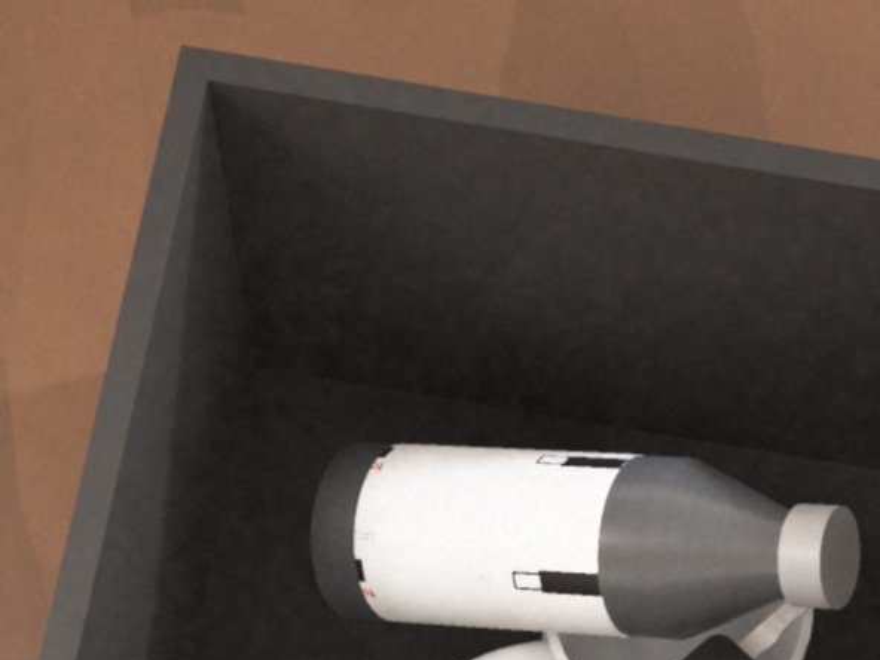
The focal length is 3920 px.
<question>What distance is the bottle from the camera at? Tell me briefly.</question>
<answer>It's about 1142 millimetres away.</answer>
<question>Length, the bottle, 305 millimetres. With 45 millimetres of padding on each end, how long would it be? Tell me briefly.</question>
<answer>That comes to 395 millimetres.</answer>
